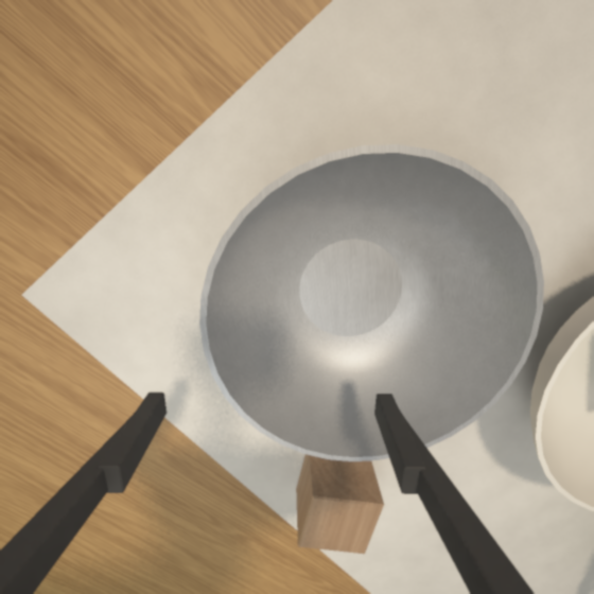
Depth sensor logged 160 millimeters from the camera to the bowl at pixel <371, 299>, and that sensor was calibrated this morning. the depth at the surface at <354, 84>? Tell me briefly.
132 millimeters.

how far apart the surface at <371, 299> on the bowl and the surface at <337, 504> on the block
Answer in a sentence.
I get 97 millimeters.

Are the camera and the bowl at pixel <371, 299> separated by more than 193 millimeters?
nope

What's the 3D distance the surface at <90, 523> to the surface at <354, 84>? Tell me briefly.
Straight line: 275 millimeters.

